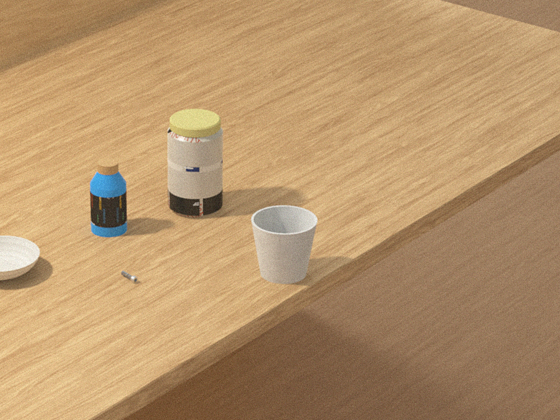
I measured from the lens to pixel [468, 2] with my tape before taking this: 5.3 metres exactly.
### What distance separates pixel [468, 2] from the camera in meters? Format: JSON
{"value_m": 5.3}

